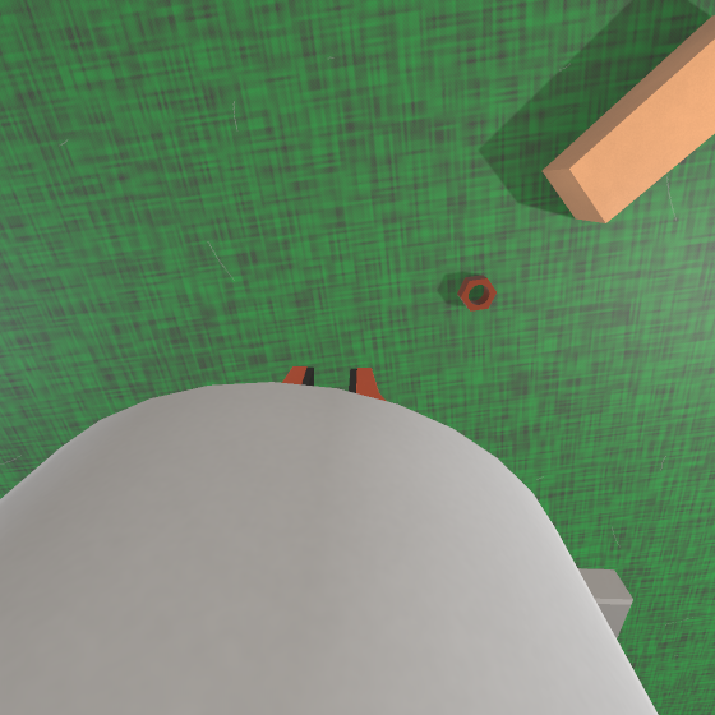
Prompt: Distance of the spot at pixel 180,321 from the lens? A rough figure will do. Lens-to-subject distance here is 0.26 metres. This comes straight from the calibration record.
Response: 0.26 metres

